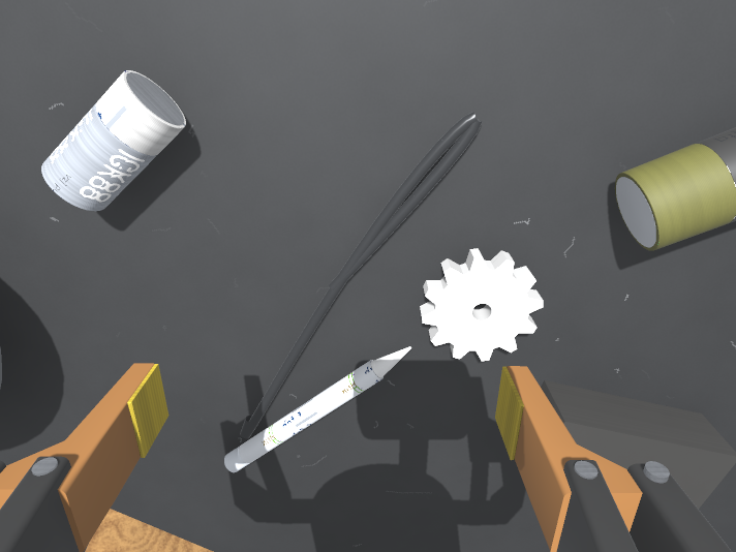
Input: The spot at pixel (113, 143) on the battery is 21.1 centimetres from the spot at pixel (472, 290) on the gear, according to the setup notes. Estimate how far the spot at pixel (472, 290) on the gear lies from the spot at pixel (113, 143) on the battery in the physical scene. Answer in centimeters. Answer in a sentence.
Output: Going straight from the spot at pixel (113, 143) on the battery to the spot at pixel (472, 290) on the gear covers 21.1 centimetres.
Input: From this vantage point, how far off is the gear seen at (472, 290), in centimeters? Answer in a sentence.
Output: Relative to the camera, the gear seen at (472, 290) sits at a depth of 29 centimetres.
